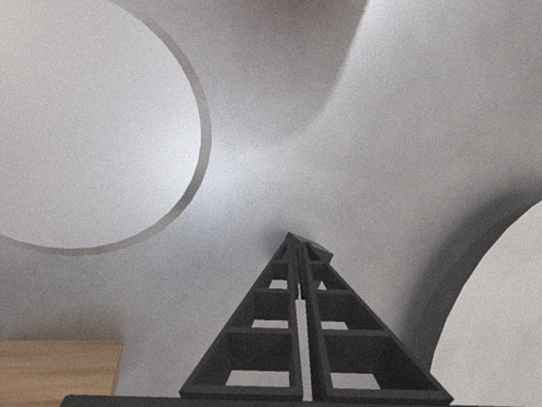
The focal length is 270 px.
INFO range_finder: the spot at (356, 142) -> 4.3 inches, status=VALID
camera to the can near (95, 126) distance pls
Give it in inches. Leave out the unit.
2.4
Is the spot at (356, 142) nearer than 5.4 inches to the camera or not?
Yes
